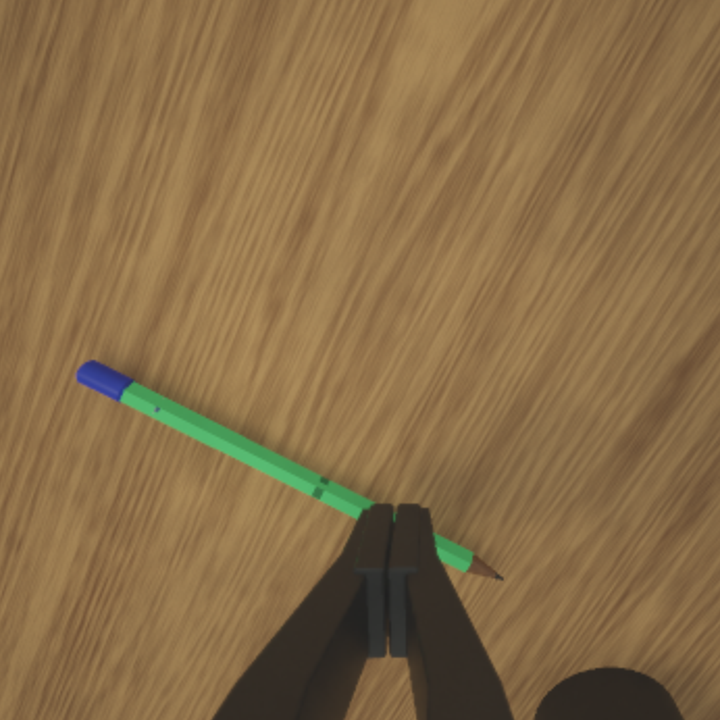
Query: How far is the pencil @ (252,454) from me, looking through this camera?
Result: about 14.4 cm
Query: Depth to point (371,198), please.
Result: about 12.9 cm
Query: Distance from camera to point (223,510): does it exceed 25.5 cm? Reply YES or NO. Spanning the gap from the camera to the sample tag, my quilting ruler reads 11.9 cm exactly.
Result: NO
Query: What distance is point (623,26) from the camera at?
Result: about 10.8 cm
